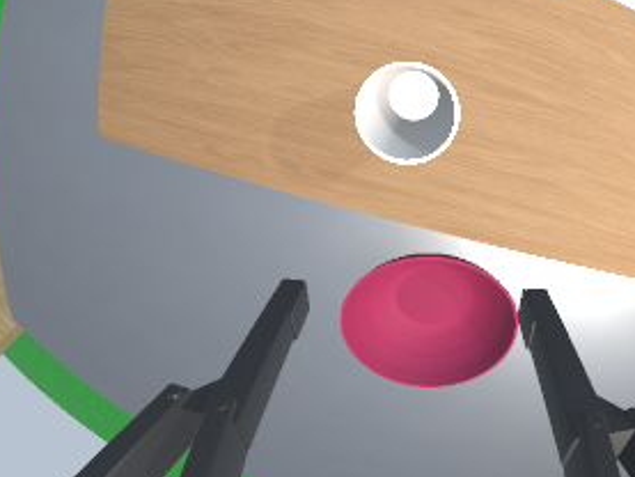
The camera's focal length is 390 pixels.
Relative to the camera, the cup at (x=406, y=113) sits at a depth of 31.5 cm.
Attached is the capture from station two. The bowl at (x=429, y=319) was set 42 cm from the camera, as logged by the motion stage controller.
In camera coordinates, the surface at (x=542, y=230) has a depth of 33.7 cm.
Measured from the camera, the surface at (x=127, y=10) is 34.7 cm away.
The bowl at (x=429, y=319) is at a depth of 42 cm.
